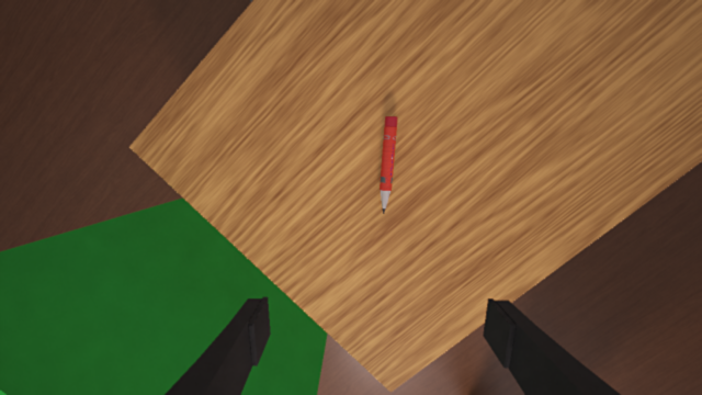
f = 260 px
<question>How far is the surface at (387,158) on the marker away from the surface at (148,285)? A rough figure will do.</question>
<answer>approximately 21 in</answer>
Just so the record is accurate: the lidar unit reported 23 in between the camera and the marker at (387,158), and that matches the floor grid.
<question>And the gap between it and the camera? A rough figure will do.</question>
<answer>23 in</answer>
